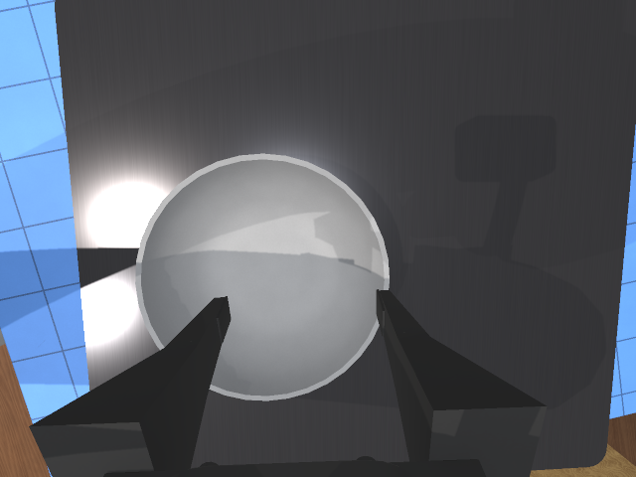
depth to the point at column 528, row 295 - 261 mm
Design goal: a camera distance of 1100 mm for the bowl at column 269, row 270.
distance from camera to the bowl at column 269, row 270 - 244 mm
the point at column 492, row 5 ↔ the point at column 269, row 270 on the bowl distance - 216 mm
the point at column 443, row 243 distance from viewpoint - 253 mm
